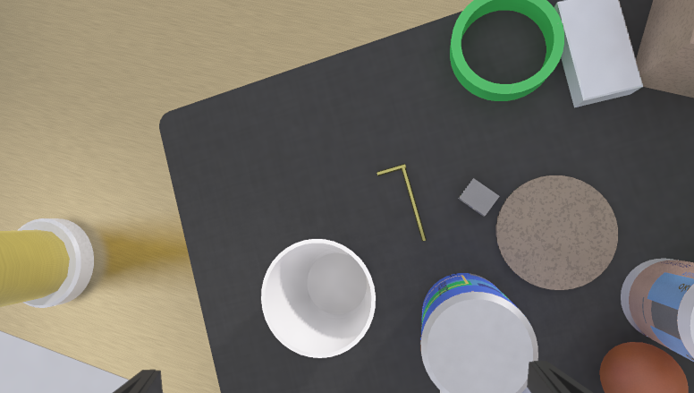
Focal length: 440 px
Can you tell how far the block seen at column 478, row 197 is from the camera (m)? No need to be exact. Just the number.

0.38

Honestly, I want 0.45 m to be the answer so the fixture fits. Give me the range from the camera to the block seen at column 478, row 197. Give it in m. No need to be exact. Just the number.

0.38

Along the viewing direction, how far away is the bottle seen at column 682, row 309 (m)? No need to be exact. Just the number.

0.28

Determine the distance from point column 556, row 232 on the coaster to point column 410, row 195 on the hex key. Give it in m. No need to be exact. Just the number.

0.13

